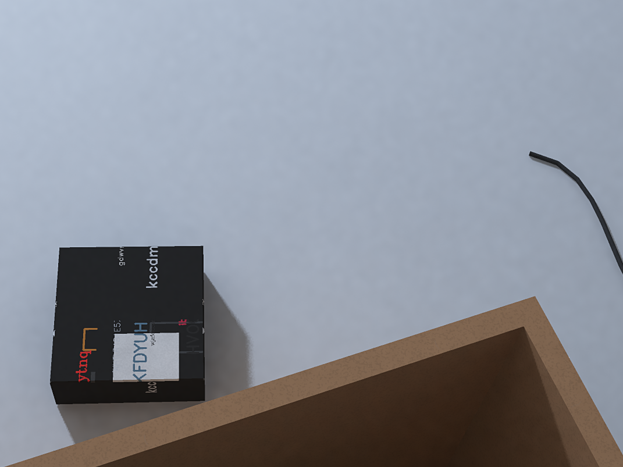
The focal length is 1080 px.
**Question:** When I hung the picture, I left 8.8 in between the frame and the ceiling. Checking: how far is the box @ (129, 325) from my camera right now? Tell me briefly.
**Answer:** I'd estimate 22.6 in.

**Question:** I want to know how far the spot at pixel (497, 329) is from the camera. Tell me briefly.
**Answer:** Estimated at 17 in.

